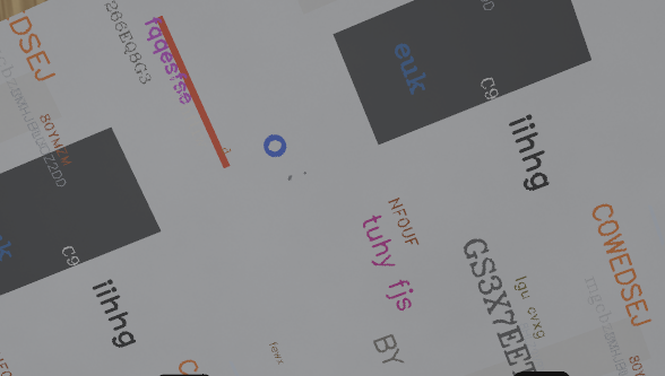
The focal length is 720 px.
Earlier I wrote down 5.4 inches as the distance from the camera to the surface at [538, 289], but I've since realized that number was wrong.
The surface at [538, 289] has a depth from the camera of 9 inches.
